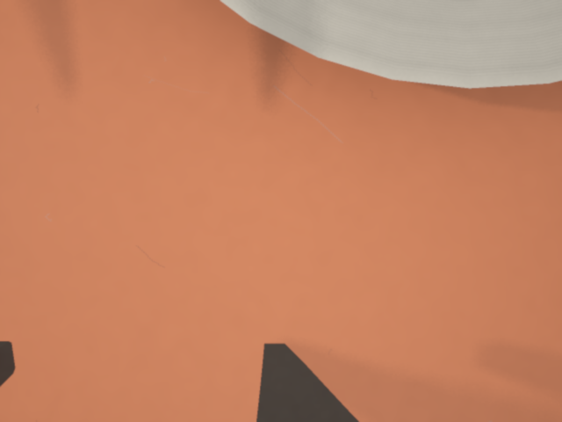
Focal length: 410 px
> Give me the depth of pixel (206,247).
15cm from the camera.
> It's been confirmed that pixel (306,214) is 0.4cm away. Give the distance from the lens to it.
I think there's been a mix-up: it looks like 14.8cm, not 0.4cm.
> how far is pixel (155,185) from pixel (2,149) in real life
Estimated: 5.8cm.
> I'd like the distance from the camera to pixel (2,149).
15.1cm, roughly.
